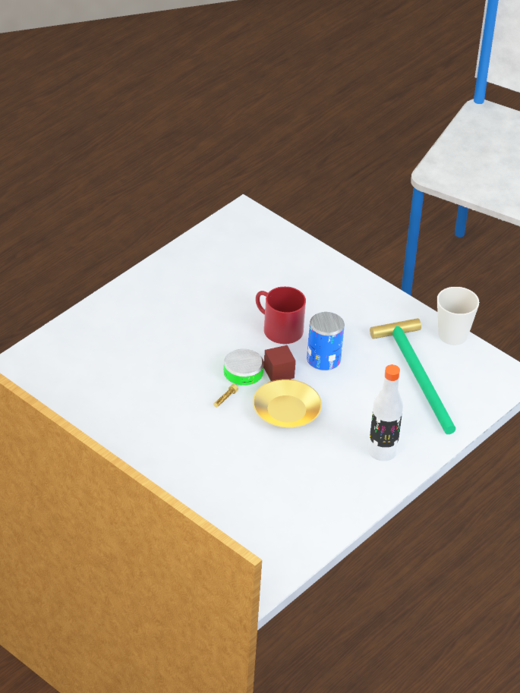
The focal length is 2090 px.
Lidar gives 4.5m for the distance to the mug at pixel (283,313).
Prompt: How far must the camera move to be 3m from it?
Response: Going by the figure you gave, it's 1.5m.

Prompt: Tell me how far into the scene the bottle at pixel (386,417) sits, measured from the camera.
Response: The depth is 4.23m.

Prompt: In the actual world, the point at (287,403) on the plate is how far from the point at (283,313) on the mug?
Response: Straight line: 0.21m.

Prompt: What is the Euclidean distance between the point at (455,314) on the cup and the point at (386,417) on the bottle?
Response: 0.38m

